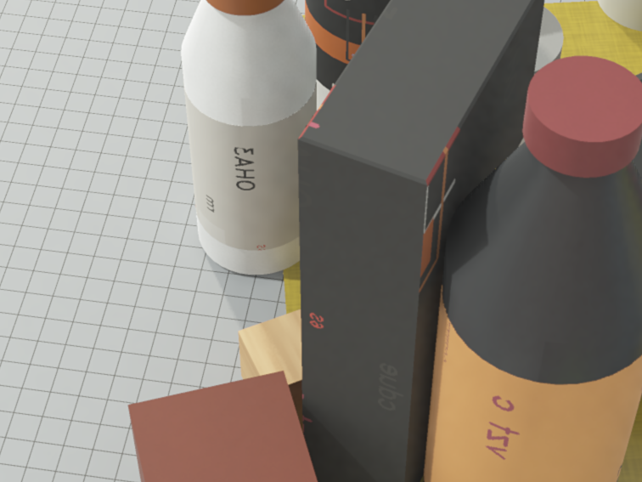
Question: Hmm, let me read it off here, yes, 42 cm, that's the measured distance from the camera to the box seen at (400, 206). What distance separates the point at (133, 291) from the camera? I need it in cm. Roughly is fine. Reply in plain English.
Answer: It's 61 cm away.

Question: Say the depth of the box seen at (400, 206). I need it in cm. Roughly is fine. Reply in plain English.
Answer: 42 cm.

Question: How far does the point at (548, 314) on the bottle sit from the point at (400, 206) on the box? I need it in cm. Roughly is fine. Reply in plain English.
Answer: Straight line: 5 cm.

